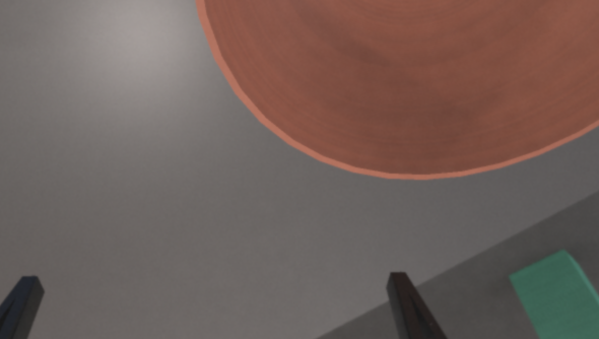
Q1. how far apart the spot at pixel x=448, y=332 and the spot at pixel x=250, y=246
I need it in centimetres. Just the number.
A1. 172.3

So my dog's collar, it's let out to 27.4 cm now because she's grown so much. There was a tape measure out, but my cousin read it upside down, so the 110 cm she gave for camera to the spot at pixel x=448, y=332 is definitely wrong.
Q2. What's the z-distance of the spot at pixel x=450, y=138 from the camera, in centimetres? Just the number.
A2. 23.9

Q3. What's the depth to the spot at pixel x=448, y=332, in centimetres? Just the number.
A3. 188.4

